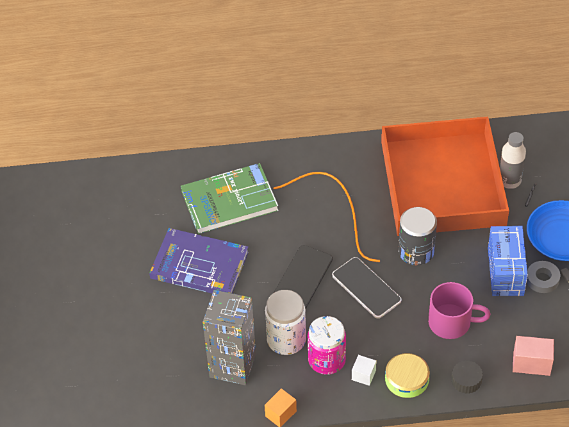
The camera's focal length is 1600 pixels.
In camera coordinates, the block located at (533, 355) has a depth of 3.07 m.
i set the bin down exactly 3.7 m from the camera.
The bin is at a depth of 3.7 m.
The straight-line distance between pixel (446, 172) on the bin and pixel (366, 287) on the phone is 0.38 m.
